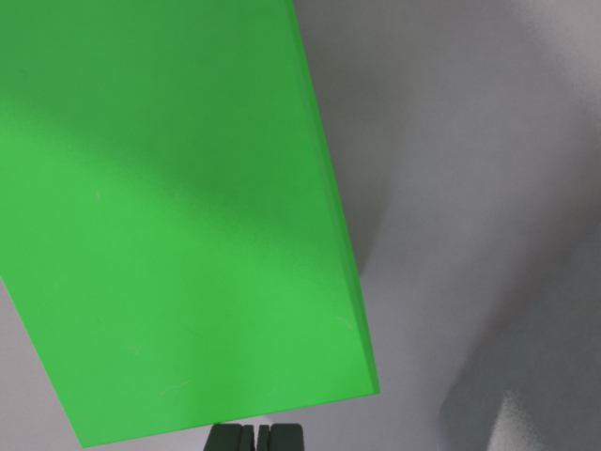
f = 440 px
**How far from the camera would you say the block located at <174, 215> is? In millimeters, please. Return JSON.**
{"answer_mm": 53}

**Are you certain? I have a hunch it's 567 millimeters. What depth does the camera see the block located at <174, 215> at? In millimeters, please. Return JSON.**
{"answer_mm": 53}

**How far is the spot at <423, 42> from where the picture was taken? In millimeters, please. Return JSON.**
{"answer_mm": 81}

